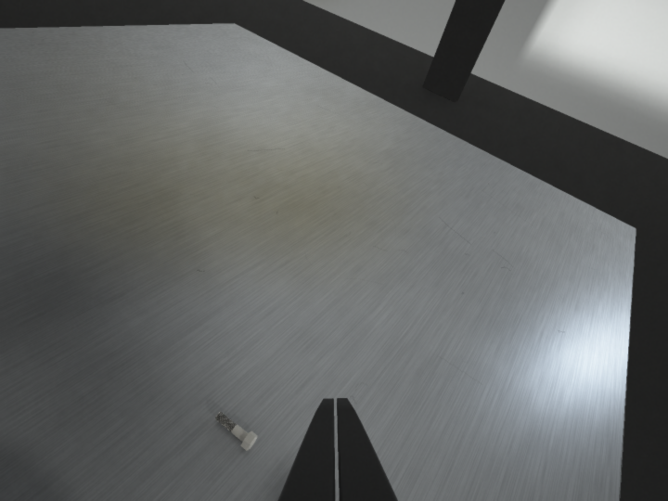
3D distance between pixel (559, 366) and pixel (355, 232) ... 16.5 cm
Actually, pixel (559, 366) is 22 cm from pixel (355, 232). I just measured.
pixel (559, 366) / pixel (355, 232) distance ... 22 cm
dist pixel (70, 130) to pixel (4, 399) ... 30.4 cm
